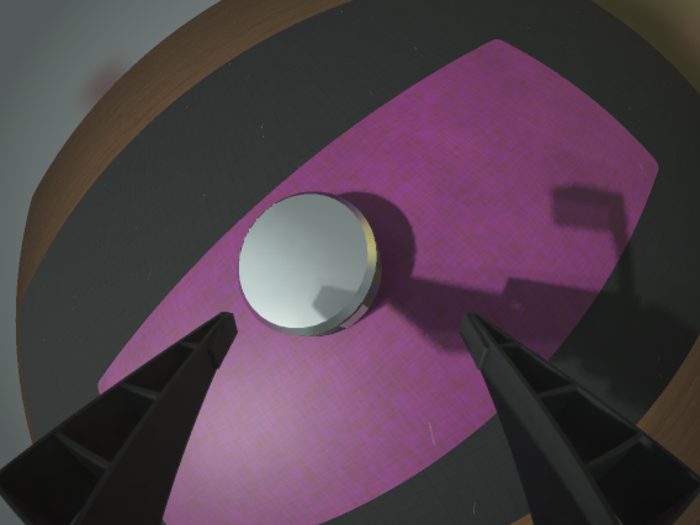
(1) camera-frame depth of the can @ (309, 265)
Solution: about 147 mm
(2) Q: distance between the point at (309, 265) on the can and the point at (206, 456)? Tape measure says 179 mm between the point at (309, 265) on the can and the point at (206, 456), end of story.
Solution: 179 mm
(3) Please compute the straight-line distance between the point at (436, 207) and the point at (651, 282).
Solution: about 192 mm
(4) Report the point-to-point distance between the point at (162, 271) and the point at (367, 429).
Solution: about 220 mm
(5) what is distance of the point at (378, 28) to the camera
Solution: about 252 mm
